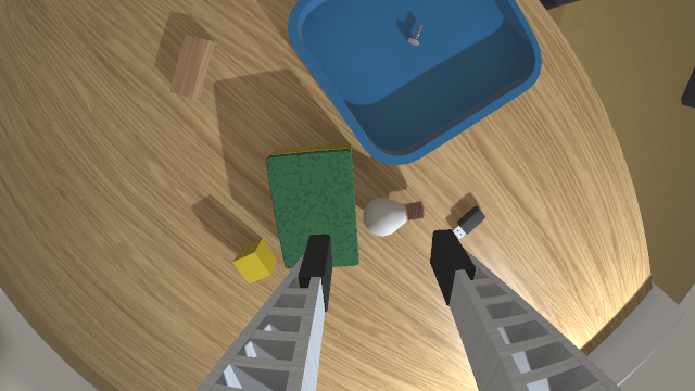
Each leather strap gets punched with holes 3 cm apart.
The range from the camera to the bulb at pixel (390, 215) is 25 cm.
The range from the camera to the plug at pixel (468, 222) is 27 cm.
